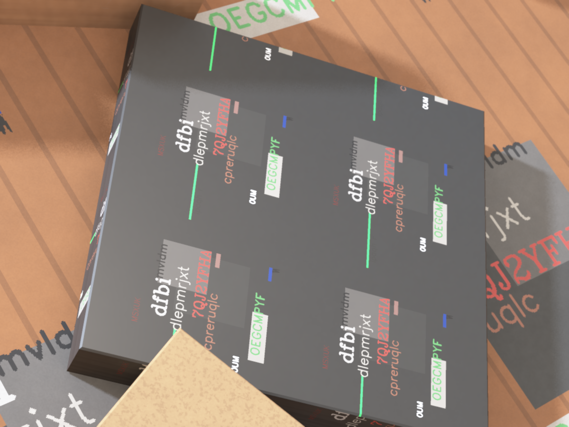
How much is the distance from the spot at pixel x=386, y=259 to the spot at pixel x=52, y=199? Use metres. 0.143 m
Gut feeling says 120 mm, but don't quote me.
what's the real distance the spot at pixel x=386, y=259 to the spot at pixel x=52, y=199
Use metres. 0.143 m
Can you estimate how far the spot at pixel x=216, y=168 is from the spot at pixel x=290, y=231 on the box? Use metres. 0.041 m
